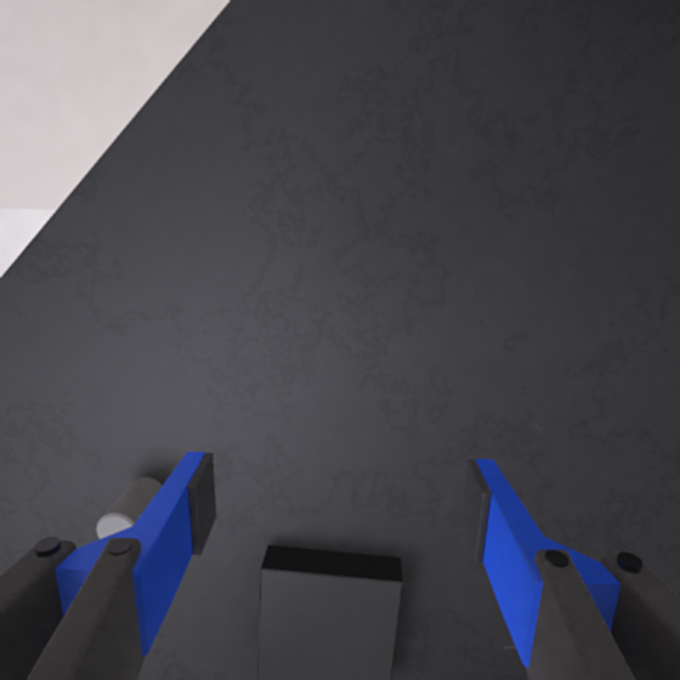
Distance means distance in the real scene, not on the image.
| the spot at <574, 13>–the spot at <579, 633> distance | 0.25 m |
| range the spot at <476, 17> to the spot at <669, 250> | 0.15 m |
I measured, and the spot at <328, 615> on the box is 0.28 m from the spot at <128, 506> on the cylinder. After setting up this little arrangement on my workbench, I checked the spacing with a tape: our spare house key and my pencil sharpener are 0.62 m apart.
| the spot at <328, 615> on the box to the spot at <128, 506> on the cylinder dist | 0.28 m |
